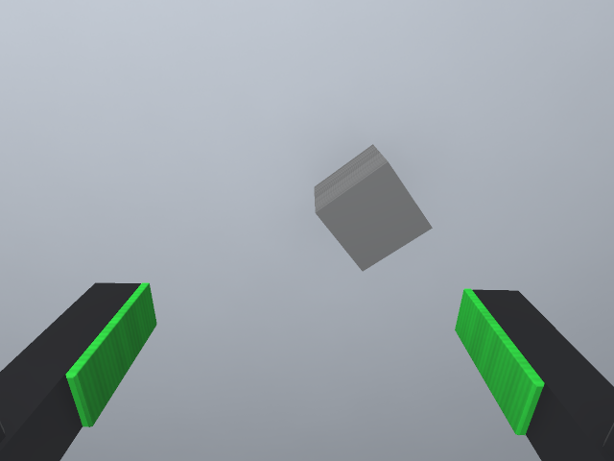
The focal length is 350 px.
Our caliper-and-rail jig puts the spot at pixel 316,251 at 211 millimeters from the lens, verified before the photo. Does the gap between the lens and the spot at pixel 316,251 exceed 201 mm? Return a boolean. True
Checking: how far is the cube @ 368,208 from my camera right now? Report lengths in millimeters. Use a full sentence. The cube @ 368,208 is at a depth of 158 mm.
